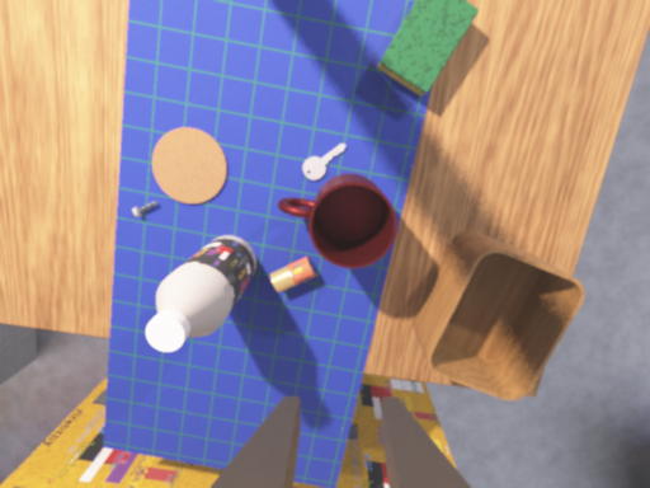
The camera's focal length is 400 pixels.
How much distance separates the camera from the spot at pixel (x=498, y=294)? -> 49.8 centimeters.
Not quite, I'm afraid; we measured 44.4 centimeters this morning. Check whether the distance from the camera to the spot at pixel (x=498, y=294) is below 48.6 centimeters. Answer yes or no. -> Yes.
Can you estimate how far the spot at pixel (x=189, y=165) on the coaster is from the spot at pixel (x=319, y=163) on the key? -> 13.5 centimeters.
